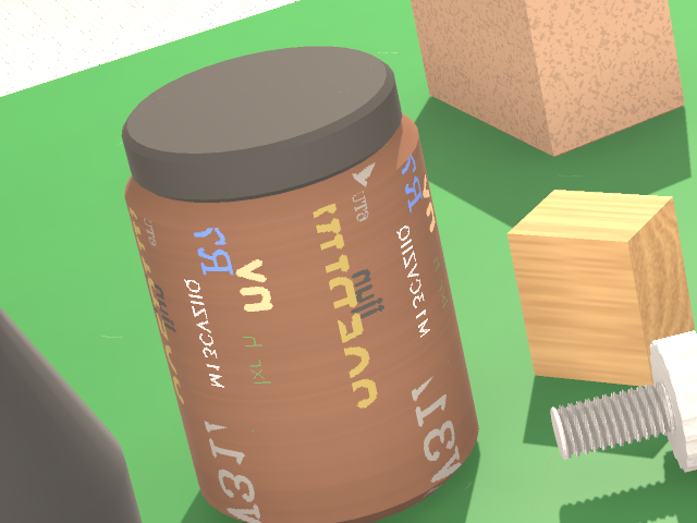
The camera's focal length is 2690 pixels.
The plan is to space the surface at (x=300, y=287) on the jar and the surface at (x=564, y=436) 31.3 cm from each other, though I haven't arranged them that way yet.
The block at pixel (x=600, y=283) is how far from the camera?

80.9 cm

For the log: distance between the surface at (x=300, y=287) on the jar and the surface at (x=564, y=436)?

8.7 cm

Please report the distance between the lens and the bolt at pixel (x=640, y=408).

75.7 cm

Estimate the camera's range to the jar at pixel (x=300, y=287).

73.8 cm

